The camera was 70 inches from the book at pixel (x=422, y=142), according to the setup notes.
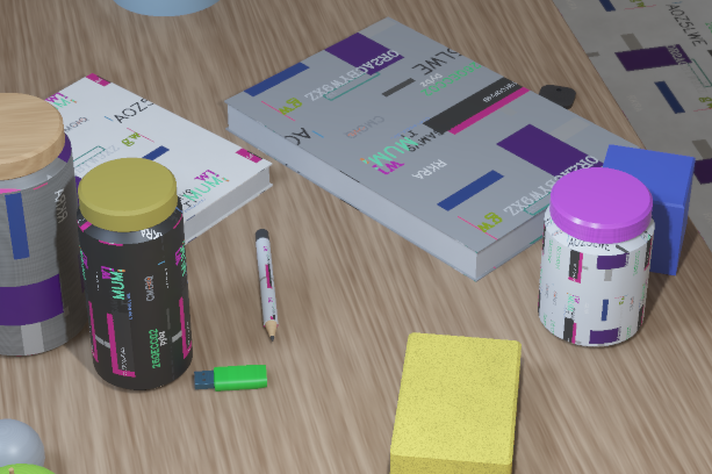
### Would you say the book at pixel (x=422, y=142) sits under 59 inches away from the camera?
no

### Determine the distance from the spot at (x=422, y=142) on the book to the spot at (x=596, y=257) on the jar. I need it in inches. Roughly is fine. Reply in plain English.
Straight line: 12 inches.

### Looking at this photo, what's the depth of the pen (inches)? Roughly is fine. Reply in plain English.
64 inches.

